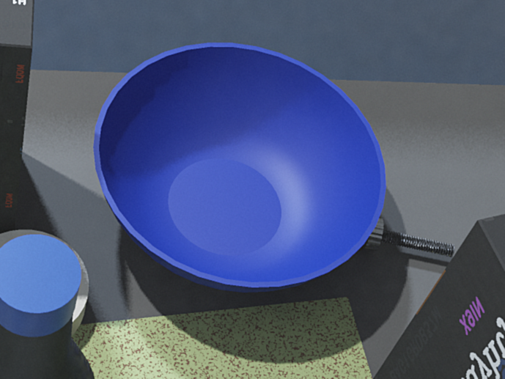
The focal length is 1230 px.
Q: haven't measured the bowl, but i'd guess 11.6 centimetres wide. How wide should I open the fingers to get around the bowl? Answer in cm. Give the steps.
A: Distance from the camera ≈ 67.3 cm
Endpoints: (93, 147), (385, 189)
Size in the image = √((385 − 93)² + (189 − 147)²) = 295 px
True size = distance from the camera × size in the image / focal length = 67.3 × 295 / 1230 = 16.1 cm
